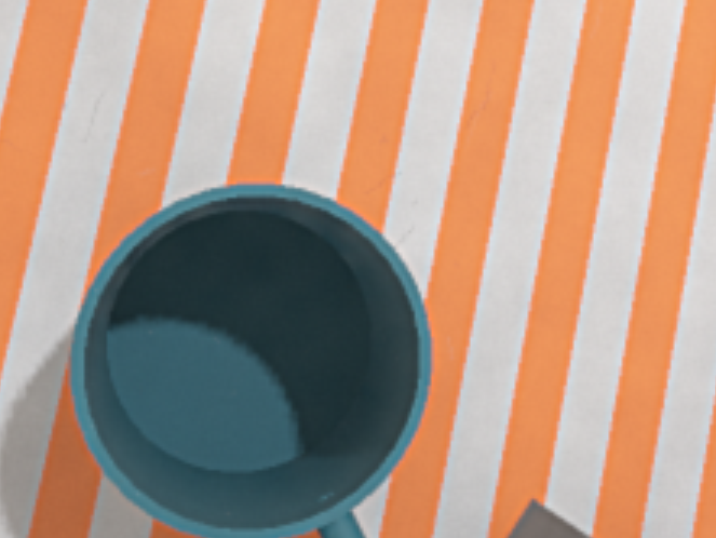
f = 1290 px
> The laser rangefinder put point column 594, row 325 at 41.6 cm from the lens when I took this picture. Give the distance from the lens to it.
41.6 cm.
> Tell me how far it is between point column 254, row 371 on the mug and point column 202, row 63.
9.5 cm.
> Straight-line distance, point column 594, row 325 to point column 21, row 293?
17.7 cm.
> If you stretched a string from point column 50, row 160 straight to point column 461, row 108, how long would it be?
12.6 cm.
